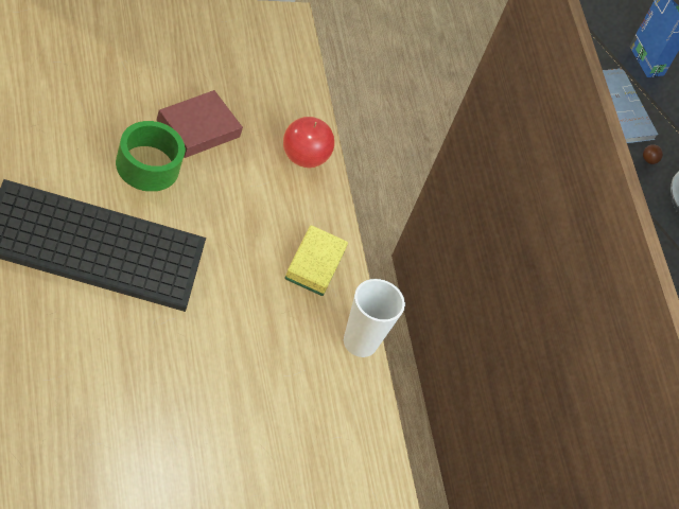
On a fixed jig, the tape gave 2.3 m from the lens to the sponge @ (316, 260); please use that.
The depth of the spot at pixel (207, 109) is 2.4 m.
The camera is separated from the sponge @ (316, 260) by 2.3 m.
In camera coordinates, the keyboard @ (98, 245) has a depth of 2.2 m.
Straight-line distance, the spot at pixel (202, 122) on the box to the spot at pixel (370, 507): 0.6 m.
